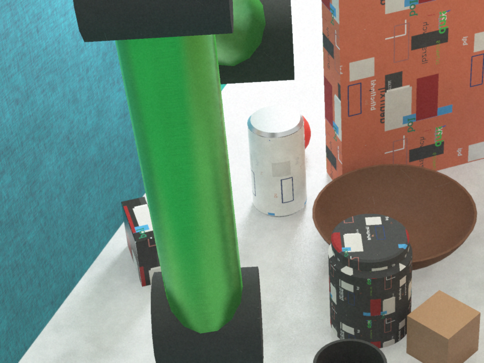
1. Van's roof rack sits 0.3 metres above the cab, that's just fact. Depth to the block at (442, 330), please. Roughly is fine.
About 1.2 metres
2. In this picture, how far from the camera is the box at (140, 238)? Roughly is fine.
About 1.3 metres
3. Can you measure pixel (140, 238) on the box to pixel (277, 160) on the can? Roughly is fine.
About 0.2 metres
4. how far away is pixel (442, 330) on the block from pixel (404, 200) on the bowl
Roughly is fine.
About 0.3 metres
